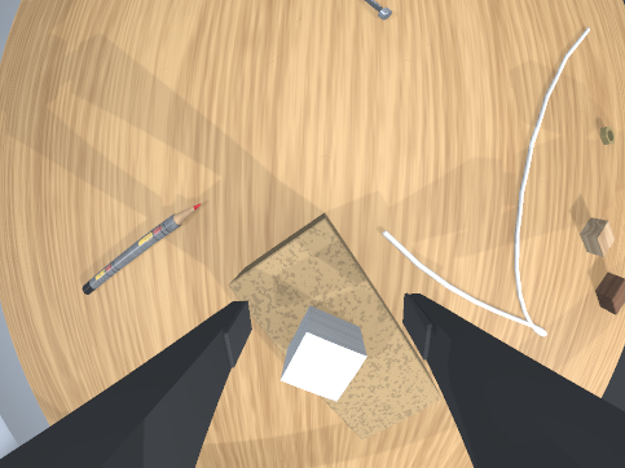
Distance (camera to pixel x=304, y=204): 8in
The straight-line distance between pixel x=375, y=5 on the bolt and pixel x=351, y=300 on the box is 9in.
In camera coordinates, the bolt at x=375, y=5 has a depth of 7in.
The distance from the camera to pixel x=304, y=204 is 8in.
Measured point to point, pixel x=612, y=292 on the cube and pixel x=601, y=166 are 5in apart.
